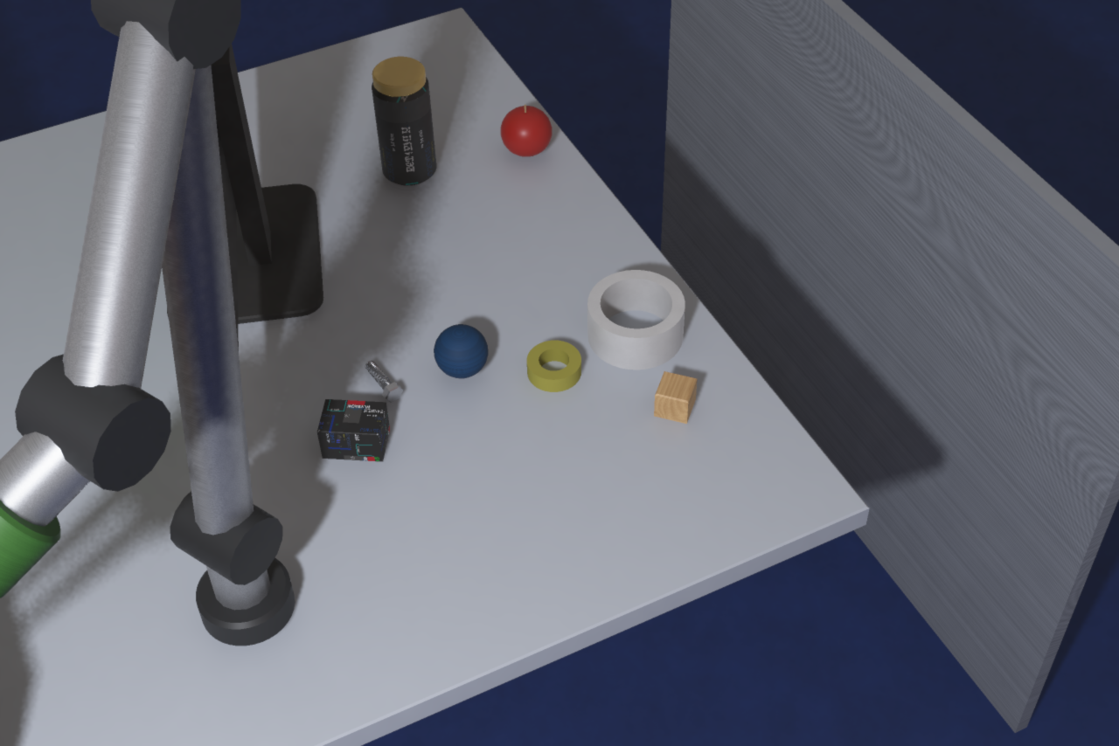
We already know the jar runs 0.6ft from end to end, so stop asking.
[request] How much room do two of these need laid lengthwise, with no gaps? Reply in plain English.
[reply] That comes to 1.2ft.
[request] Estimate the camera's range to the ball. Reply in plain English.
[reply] Depth: 6.1ft.
